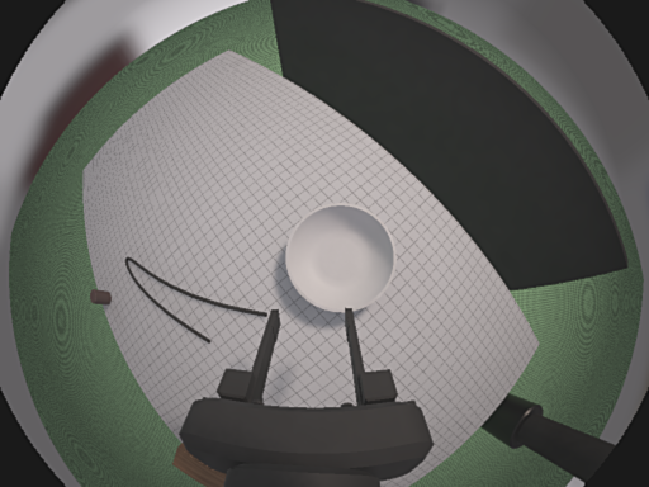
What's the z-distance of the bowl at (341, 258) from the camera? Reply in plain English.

The distance between the lens and the bowl at (341, 258) is 251 mm.

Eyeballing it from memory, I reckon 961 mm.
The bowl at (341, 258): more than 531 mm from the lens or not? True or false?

False.

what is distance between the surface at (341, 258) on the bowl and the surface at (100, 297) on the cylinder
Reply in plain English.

Straight-line distance, the surface at (341, 258) on the bowl to the surface at (100, 297) on the cylinder: 381 mm.

